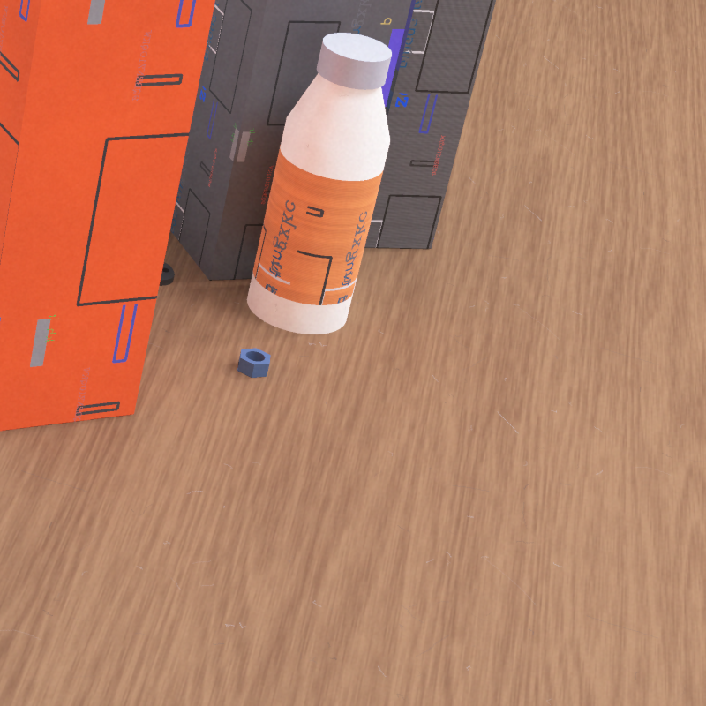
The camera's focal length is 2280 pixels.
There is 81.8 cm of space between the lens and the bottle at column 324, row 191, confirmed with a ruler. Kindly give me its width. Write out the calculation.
Depth = 81.8 cm (as stated)
Edges: (275, 171), (376, 195)
Span in pixels = sqrt((376 - 275)**2 + (195 - 171)**2) = 104 px
Actual span = depth * span in pixels / focal length = 81.8 * 104 / 2280 = 3.7 cm
